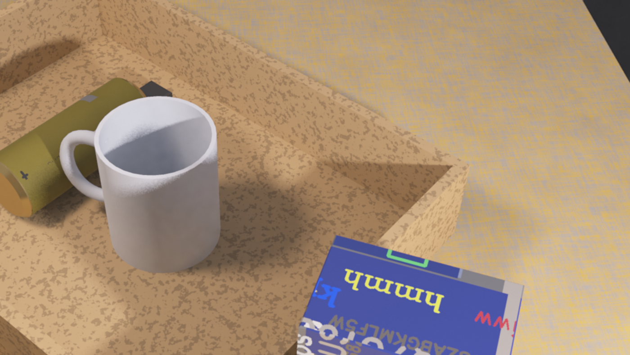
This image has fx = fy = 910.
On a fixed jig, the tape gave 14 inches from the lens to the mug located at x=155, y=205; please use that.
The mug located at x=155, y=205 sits 14 inches from the camera.
